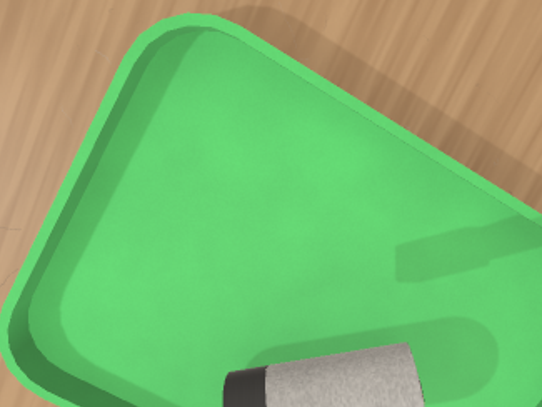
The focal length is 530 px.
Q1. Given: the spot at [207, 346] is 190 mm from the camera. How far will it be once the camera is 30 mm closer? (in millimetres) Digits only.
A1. 160

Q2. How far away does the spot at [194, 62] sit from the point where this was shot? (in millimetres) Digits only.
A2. 170

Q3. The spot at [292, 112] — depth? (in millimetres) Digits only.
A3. 171

